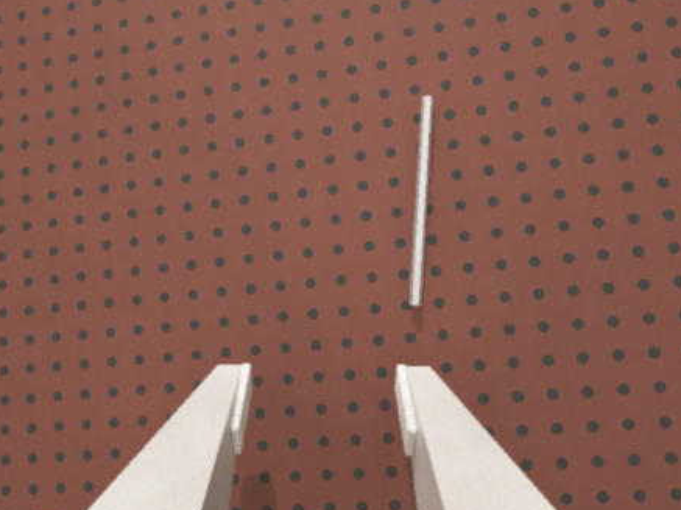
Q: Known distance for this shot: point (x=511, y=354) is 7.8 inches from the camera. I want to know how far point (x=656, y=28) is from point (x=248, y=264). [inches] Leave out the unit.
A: 7
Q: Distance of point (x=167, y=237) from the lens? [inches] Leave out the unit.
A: 8.5
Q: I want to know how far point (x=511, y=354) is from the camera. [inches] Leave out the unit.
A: 7.8
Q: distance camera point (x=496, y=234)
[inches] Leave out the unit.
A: 8
